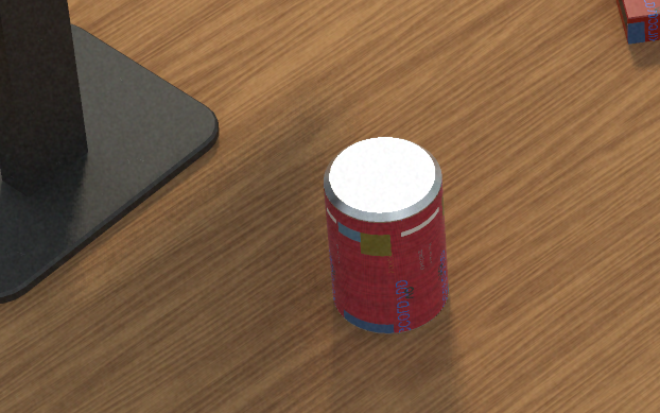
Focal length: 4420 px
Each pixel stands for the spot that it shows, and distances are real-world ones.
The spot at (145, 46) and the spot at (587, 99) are 0.3 m apart.
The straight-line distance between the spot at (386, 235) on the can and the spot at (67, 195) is 0.3 m.
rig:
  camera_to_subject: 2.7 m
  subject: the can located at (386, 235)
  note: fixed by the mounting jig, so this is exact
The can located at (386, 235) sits 2.7 m from the camera.
